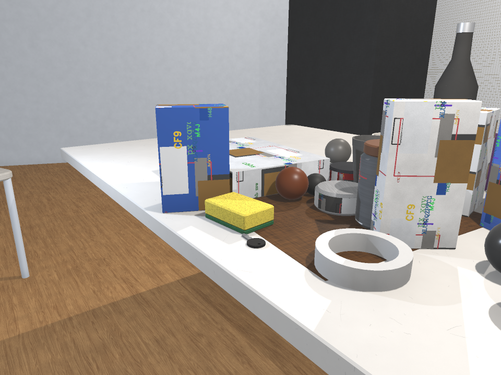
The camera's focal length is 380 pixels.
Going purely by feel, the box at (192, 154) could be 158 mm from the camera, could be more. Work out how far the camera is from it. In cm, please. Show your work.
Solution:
True size ~ 10.6 cm
Edges: (158, 159), (229, 155)
Size in pixels = sqrt((229 - 158)**2 + (159 - 155)**2) = 71 px
Depth = focal length * true size / size in pixels = 380 * 10.6 / 71 = 56.7 cm
